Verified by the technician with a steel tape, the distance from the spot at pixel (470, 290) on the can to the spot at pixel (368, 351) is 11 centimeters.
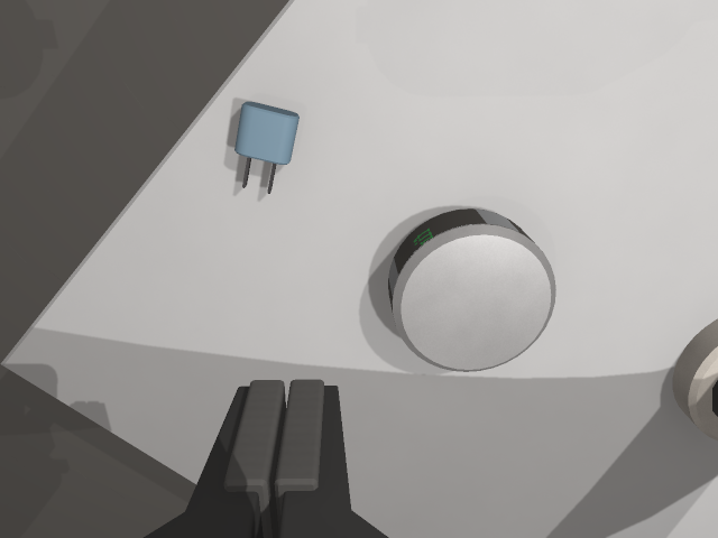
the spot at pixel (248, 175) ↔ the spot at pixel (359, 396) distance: 20.4 centimeters
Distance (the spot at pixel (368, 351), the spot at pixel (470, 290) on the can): 11 centimeters
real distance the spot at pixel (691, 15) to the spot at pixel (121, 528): 179.9 centimeters
